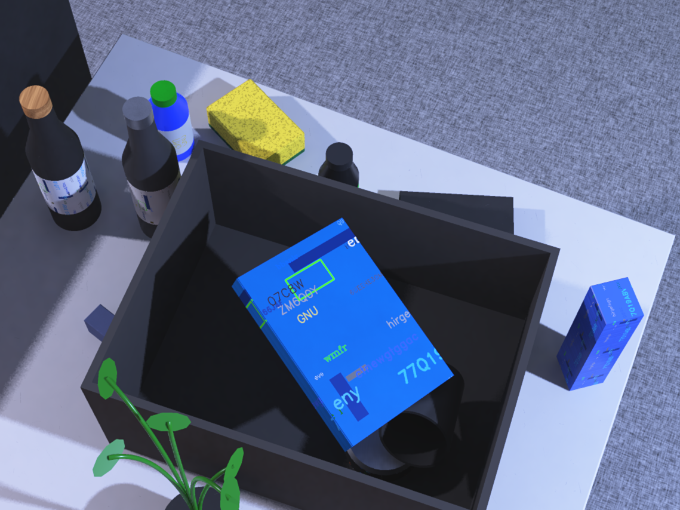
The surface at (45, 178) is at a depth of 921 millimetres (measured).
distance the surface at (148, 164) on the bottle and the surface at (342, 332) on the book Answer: Roughly 211 millimetres.
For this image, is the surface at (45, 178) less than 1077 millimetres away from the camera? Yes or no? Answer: Yes.
